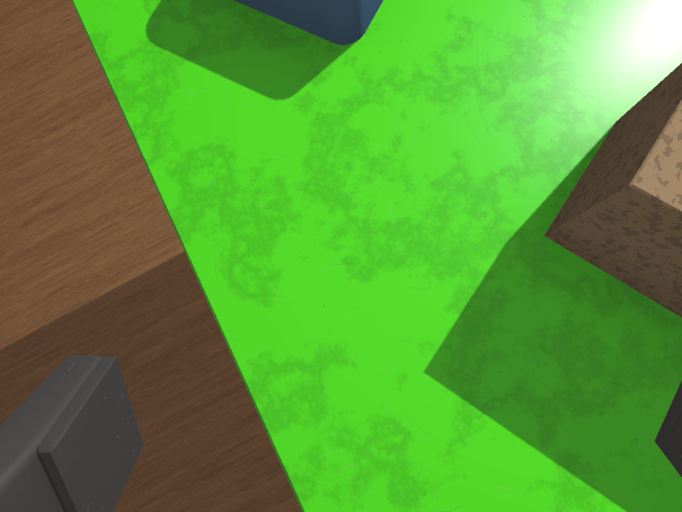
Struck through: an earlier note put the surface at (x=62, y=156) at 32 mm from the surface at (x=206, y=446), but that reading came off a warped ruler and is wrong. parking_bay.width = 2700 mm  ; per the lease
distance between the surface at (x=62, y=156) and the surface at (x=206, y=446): 755 mm
